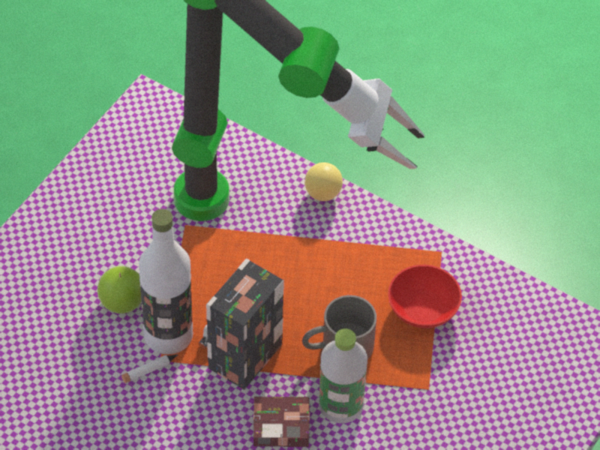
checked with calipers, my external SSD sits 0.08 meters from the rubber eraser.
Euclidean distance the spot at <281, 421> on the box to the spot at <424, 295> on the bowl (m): 0.33
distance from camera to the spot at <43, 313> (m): 3.32
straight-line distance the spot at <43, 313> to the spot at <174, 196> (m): 0.29
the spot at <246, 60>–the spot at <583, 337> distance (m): 1.7
